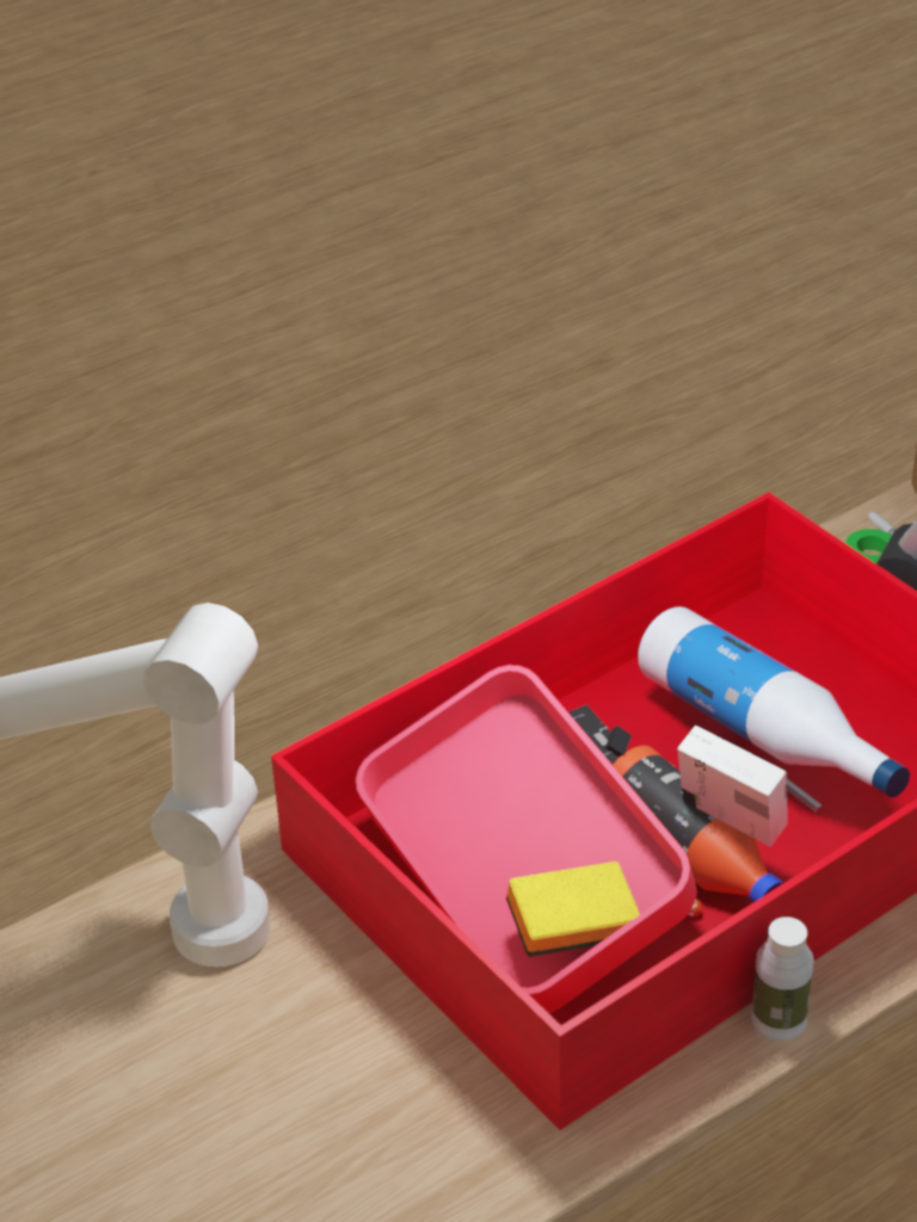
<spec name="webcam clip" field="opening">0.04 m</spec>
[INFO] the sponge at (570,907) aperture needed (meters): 0.07
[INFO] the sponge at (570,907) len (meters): 0.1
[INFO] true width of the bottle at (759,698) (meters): 0.07
